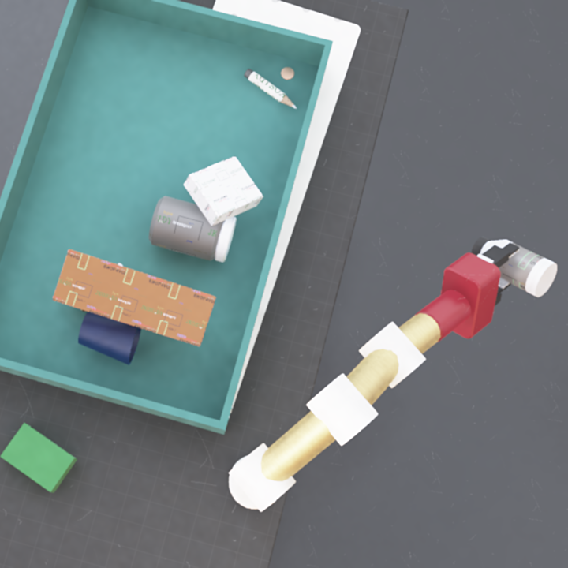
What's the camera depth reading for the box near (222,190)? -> approx. 4.6 ft
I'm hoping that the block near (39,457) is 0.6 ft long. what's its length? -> approx. 0.3 ft
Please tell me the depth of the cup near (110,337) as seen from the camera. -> approx. 4.6 ft
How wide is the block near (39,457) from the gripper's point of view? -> approx. 0.2 ft
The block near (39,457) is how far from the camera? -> approx. 4.5 ft
